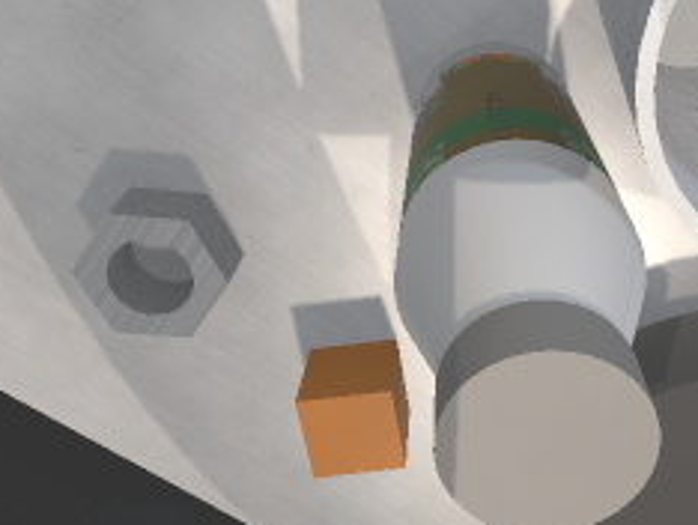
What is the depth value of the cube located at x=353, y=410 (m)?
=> Estimated at 0.255 meters.
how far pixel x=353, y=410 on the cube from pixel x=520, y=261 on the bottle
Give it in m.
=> Straight line: 0.142 meters.
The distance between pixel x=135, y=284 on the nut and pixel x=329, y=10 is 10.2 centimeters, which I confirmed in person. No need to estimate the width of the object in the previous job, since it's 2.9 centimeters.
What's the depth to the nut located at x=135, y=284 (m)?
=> Depth: 0.265 meters.
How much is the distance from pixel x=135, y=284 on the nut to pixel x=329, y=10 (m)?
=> It's 0.102 meters, as stated.
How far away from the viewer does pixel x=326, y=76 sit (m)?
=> The camera is 0.238 meters from pixel x=326, y=76.
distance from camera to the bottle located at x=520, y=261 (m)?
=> 0.122 meters from the camera.
